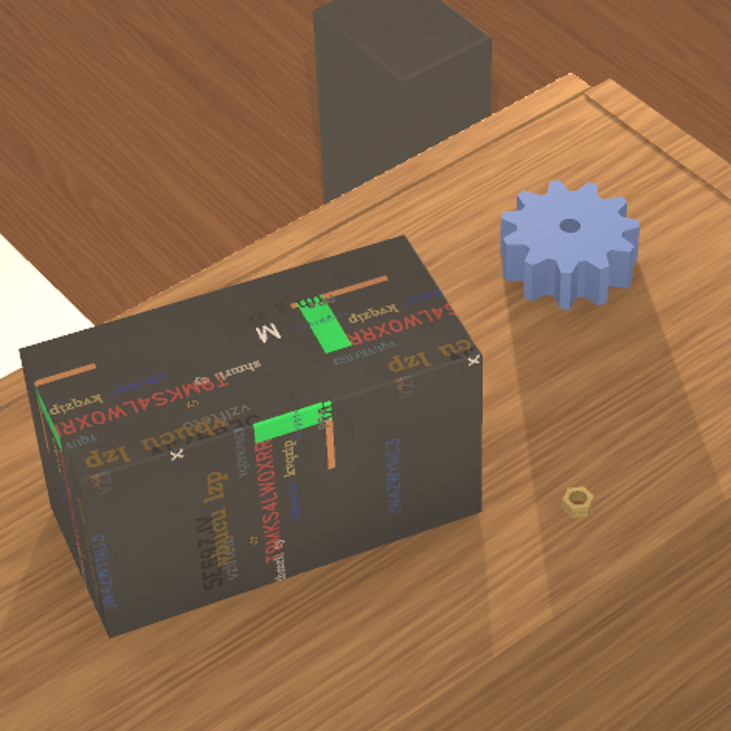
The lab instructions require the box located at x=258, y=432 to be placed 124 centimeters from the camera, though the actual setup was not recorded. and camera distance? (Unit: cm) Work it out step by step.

Actual span ≈ 9.8 cm
Opposite edges: (223, 289), (308, 569)
Apparent span = sqrt((308 - 223)^2 + (569 - 289)^2) = 293 px
Focal length ≈ 2300 px
Distance = focal length * actual span / apparent span = 2300 * 9.8 / 293 = 76.9 cm
